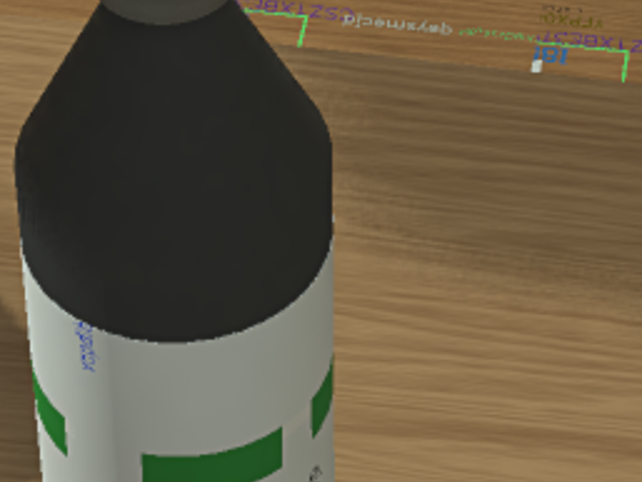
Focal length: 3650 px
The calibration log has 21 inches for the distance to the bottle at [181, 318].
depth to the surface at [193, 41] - 20 inches
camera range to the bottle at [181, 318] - 21 inches
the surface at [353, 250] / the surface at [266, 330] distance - 5 inches
